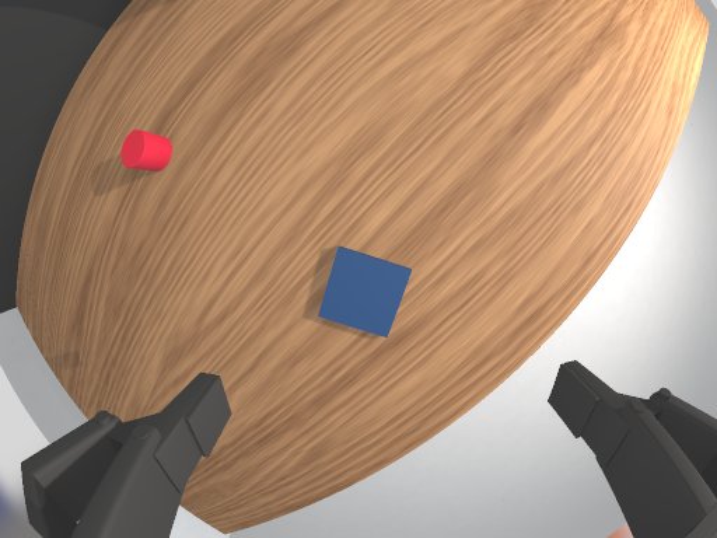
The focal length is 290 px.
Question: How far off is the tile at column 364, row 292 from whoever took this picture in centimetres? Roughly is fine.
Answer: 25 cm

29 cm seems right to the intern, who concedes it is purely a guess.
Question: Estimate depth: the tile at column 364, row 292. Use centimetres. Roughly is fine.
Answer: 25 cm

